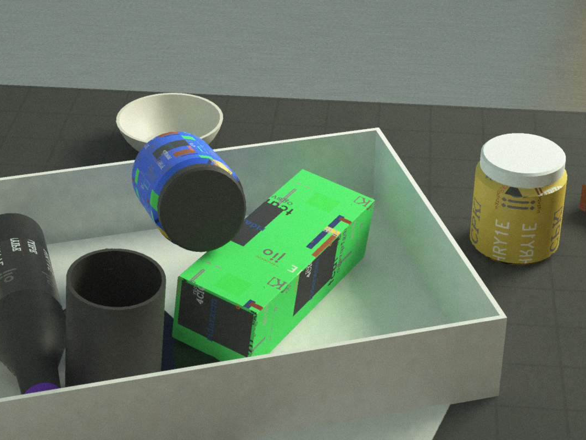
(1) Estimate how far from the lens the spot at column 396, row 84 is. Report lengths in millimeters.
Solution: The z-distance from the camera to the spot at column 396, row 84 is 3312 mm.
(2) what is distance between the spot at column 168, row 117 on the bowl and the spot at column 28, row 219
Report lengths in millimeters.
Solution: The 3D distance between the spot at column 168, row 117 on the bowl and the spot at column 28, row 219 comes to 279 mm.
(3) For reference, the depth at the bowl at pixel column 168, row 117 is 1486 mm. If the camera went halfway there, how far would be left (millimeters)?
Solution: That comes to 743 mm.
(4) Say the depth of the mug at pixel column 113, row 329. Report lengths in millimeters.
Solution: The z-distance from the camera to the mug at pixel column 113, row 329 is 1045 mm.
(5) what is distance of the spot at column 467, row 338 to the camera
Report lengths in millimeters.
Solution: The depth of the spot at column 467, row 338 is 1105 mm.
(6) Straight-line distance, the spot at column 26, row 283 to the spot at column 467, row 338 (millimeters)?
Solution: Between the spot at column 26, row 283 and the spot at column 467, row 338, the distance is 345 mm.
